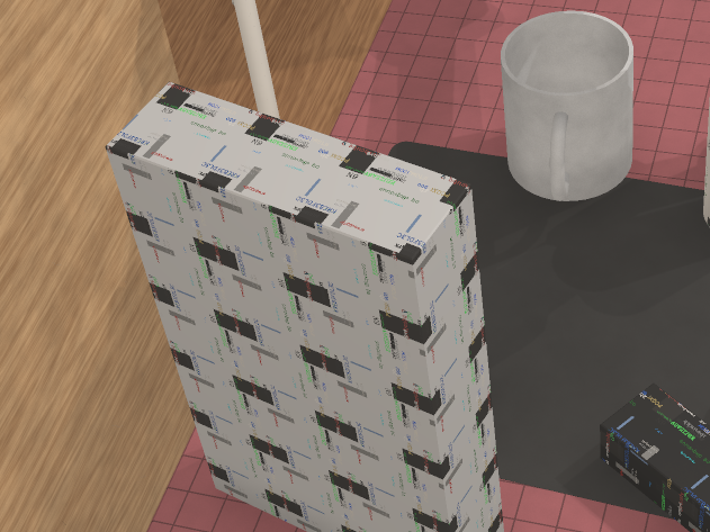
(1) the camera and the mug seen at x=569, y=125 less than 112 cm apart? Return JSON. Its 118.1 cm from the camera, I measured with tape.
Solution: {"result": false}
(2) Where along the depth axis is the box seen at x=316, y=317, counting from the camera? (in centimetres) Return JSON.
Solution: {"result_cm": 85.7}
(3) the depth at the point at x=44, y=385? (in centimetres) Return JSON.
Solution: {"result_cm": 154.5}
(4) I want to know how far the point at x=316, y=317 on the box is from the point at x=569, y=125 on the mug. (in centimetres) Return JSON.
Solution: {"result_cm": 39.5}
